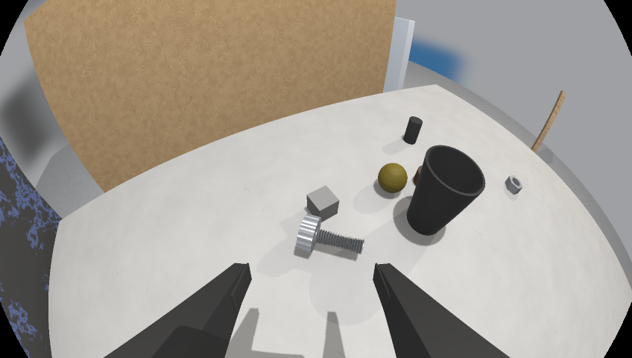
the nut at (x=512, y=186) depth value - 265 mm
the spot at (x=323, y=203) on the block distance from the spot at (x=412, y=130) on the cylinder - 217 mm
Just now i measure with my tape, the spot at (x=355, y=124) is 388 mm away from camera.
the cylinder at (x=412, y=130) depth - 330 mm
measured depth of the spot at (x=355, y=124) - 388 mm
